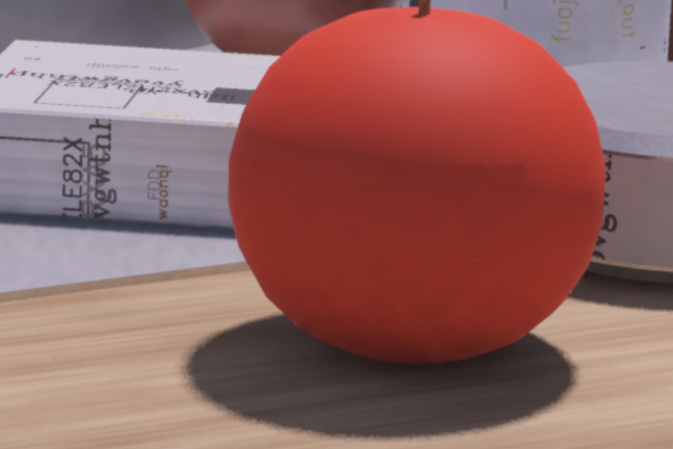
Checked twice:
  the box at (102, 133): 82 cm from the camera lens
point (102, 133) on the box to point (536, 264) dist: 16.8 cm
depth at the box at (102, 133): 82 cm
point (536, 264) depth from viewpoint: 69.6 cm
